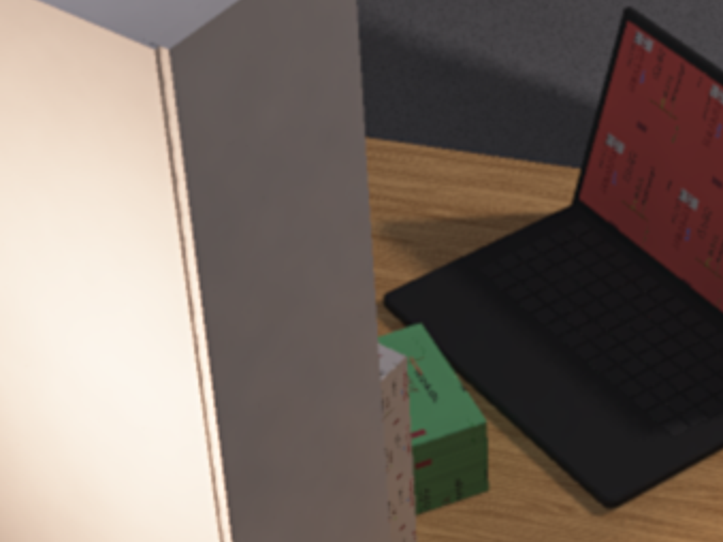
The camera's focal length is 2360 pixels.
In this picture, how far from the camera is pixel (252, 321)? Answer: Around 1.37 m
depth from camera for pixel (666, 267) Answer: Around 2.01 m
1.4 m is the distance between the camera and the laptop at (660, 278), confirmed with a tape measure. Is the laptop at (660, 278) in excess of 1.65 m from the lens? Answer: No
